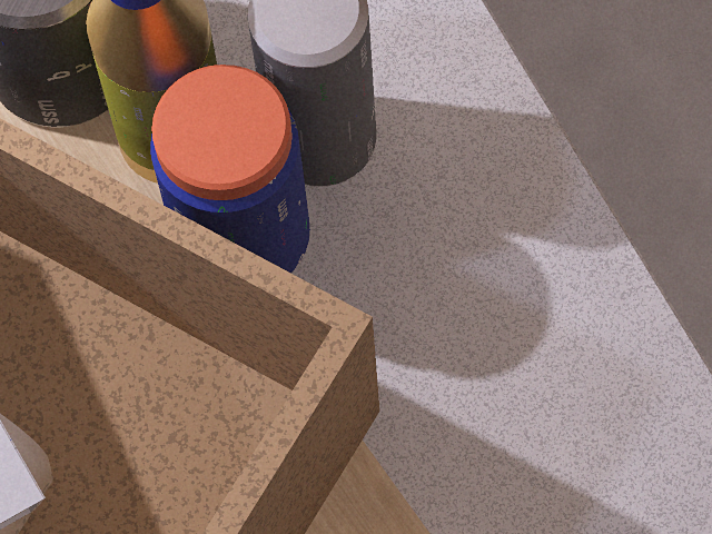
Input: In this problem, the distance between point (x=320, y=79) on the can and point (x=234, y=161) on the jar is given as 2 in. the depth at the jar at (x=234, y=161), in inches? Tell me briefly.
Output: 38.7 in from the camera.
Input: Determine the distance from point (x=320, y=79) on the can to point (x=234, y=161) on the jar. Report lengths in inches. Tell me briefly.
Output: 2 in
